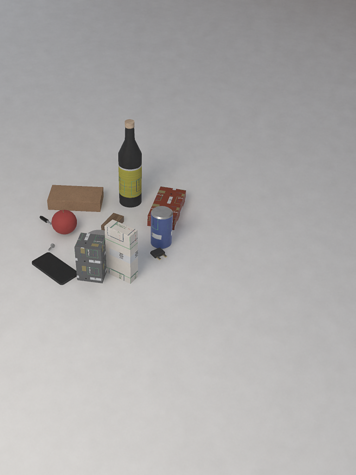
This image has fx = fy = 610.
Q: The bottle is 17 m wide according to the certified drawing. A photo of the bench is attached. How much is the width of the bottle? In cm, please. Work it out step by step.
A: 17 m can't be right, so I'll go by the picture.
Depth ≈ 196.3 cm
Opposite edges: (118, 163), (141, 163)
Size in pixels = 141 − 118 = 23 px
Physical size = depth × size in pixels ÷ focal length = 196.3 × 23 ÷ 610 = 7.4 cm
